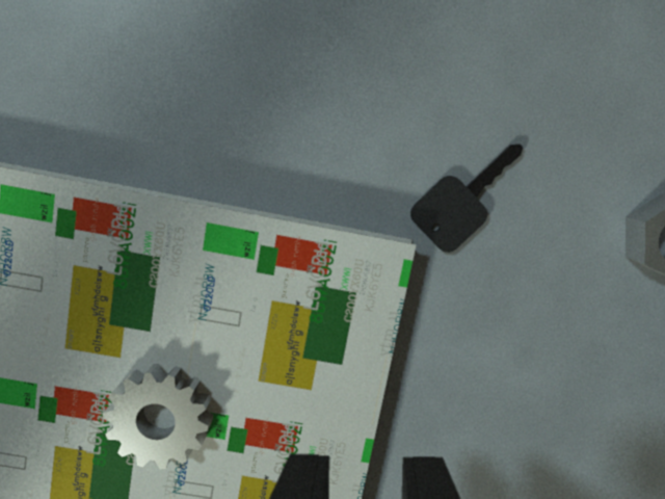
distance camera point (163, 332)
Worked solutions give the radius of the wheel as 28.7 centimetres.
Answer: It's roughly 24.2 centimetres from the lens.
